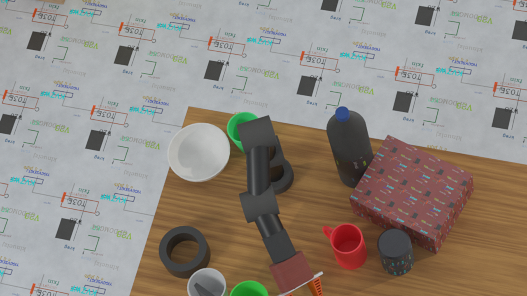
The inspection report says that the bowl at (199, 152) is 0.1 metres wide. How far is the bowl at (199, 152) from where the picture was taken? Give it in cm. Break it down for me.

True size = 10.0 cm (as stated)
Opposite edges: (177, 174), (221, 130)
Size in pixels = sqrt((221 - 177)^2 + (174 - 130)^2) = 62 px
Focal length ≈ 1540 px
Depth = focal length * true size / size in pixels = 1540 * 10.0 / 62 = 248.4 cm
